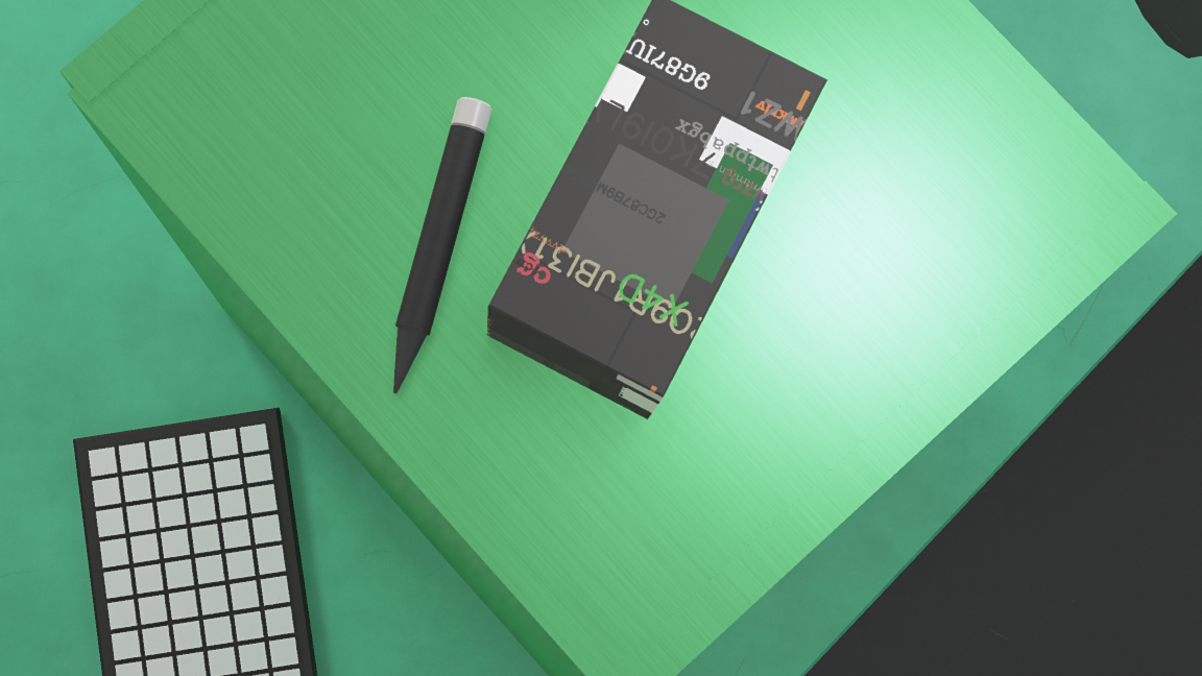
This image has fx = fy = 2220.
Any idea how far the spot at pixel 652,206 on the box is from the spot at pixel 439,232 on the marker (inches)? Around 3.8 inches, point to point.
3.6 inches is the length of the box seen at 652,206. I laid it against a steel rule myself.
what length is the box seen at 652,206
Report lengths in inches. 3.6 inches end to end.
